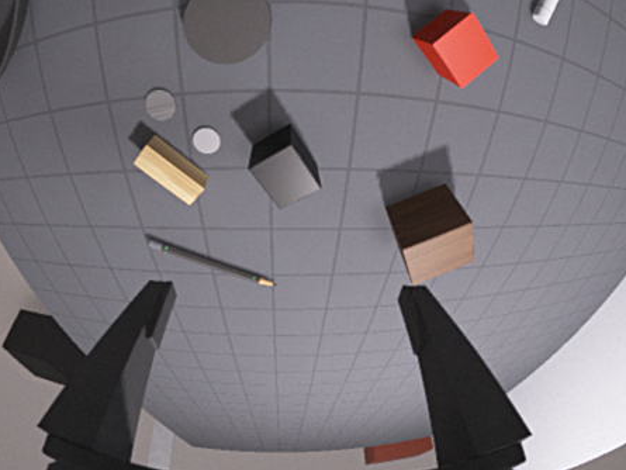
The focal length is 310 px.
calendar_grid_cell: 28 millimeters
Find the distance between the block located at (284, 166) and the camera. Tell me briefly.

That's 183 millimeters.

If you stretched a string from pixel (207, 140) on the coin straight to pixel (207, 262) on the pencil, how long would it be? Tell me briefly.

Around 118 millimeters, point to point.

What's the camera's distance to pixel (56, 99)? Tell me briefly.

Estimated at 160 millimeters.

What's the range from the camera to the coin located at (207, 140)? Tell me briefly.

The depth is 199 millimeters.

